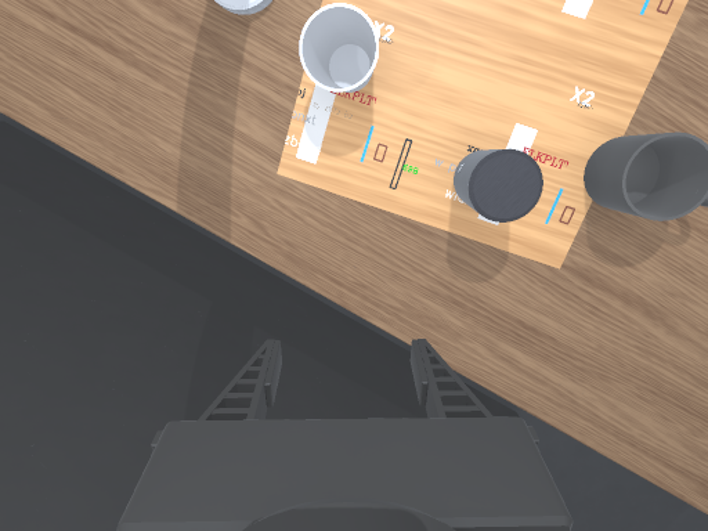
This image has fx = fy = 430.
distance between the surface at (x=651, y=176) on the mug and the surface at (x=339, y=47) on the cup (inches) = 15
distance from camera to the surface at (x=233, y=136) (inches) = 20
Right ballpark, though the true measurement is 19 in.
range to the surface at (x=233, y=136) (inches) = 19
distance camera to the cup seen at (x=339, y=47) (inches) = 17
